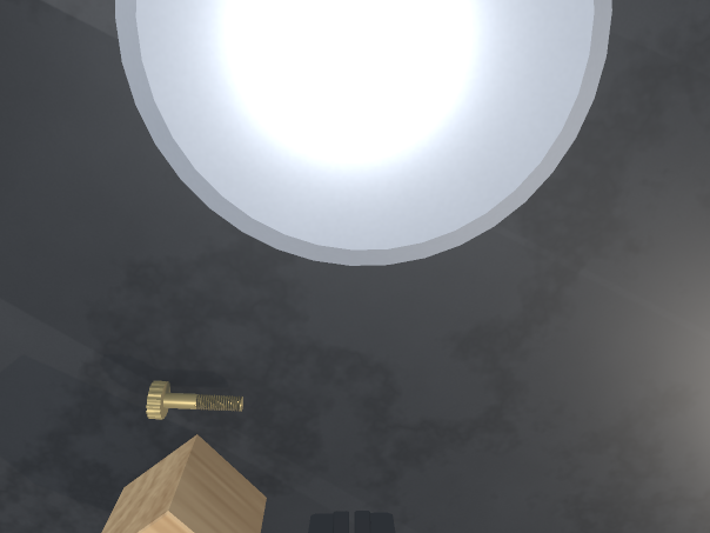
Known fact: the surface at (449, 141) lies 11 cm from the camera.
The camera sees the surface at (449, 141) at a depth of 11 cm.
